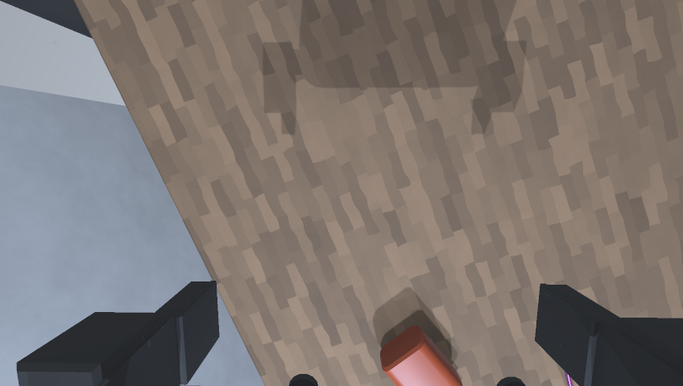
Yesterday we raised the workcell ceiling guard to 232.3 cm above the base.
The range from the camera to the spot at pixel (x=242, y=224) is 22.2 cm.
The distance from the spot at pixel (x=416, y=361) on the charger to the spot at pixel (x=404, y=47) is 20.9 cm.
